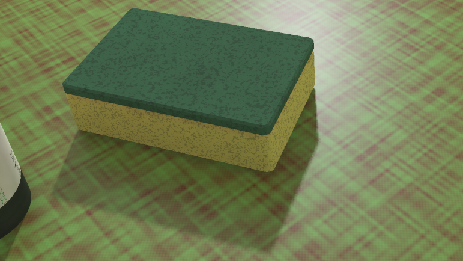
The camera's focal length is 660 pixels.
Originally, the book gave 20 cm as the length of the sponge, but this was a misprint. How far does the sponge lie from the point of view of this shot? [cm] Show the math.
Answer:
Actual size ≈ 10.9 cm
Edge pixels: (84, 58), (303, 108)
Size in the image = √((303 − 84)² + (108 − 58)²) = 225 px
Distance from the camera = focal length × actual size / size in the image = 660 × 10.9 / 225 = 32.0 cm
